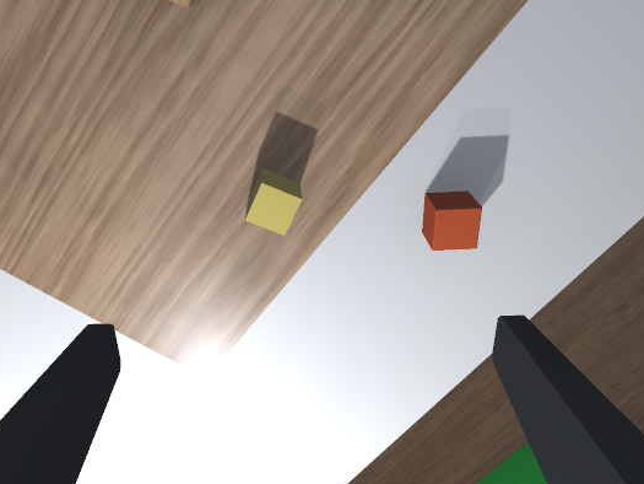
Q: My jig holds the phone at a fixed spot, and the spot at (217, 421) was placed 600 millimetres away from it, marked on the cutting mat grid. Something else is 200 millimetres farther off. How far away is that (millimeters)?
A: 800 millimetres
